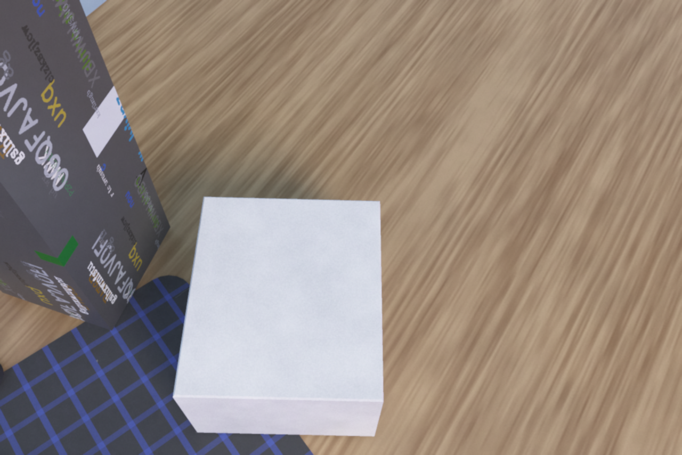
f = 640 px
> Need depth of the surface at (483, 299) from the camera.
14.7 in
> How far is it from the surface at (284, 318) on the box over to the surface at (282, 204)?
2.5 in
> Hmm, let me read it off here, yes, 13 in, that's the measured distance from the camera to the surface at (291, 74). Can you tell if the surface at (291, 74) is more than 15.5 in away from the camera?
no
